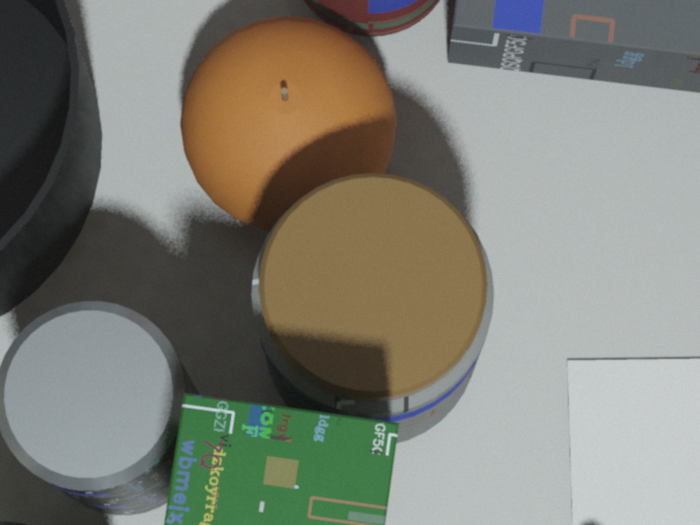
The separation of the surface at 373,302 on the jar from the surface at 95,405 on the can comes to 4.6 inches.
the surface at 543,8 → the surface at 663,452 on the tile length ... 8.2 inches
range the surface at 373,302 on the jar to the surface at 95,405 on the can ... 4.6 inches
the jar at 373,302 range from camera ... 33.2 inches
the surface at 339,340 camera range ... 33.1 inches
